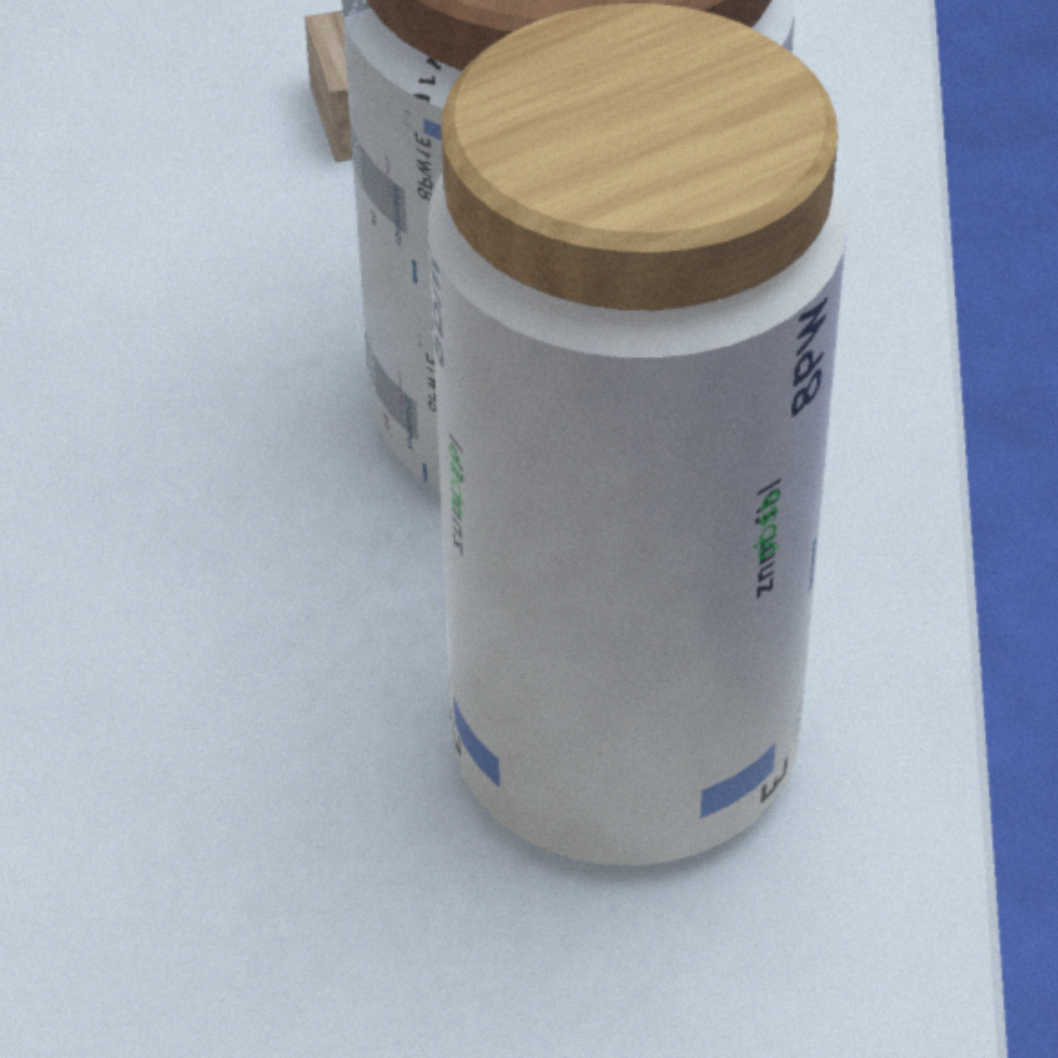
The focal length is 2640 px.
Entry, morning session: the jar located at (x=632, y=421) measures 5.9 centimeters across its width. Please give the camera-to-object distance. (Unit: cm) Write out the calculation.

Actual span = 5.9 cm, as given
Edge pixels: (438, 434), (826, 434)
Apparent span = 826 - 438 = 388 px
Distance = focal length * actual span / apparent span = 2640 * 5.9 / 388 = 40.1 cm
